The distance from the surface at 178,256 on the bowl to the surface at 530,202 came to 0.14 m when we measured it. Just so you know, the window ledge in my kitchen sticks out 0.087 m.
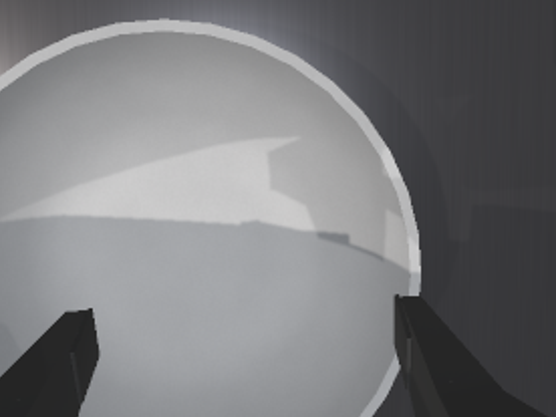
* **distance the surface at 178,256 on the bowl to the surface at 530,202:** 0.14 m
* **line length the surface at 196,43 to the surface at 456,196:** 0.12 m
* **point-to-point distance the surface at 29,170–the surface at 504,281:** 0.188 m
